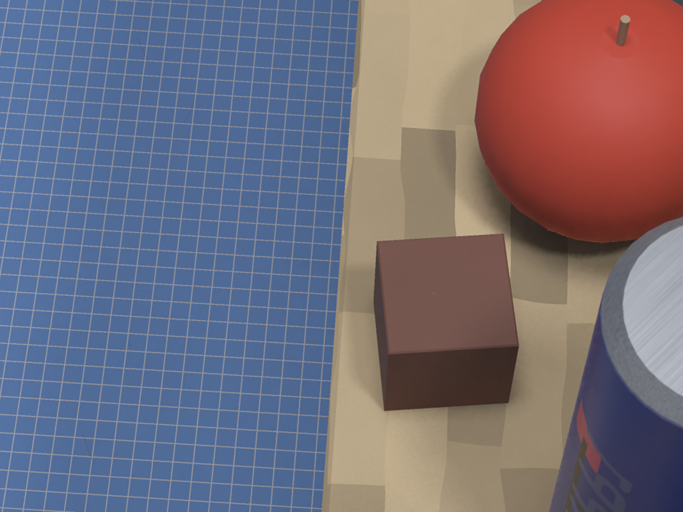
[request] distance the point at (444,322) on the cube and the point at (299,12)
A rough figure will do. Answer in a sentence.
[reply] The distance from the point at (444,322) on the cube to the point at (299,12) is 1.16 m.
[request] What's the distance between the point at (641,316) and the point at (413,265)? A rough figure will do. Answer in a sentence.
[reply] The direct distance between the point at (641,316) and the point at (413,265) works out to 0.13 m.
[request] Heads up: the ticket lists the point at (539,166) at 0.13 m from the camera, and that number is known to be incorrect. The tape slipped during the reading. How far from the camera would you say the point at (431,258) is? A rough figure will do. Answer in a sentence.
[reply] Along the camera's viewing axis, the point at (431,258) is 0.56 m out.
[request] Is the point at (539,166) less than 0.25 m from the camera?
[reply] No.
